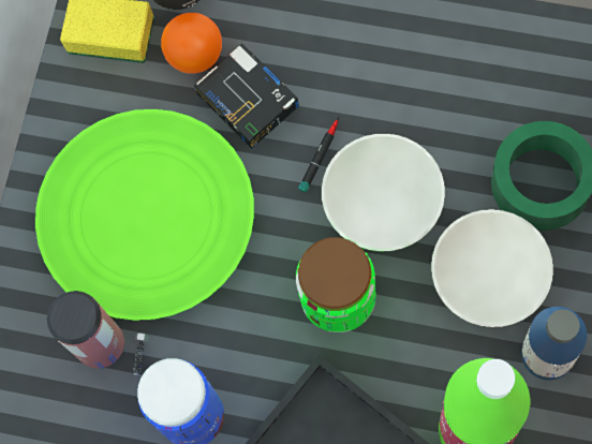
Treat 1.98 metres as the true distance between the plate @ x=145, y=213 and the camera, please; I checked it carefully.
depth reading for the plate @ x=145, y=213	1.98 metres.
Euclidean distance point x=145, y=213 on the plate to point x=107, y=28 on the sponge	0.27 metres.
